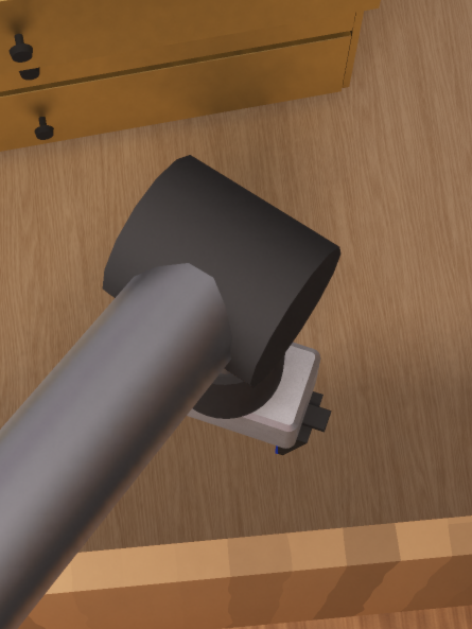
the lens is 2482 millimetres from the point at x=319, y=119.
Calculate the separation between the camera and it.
2482 millimetres
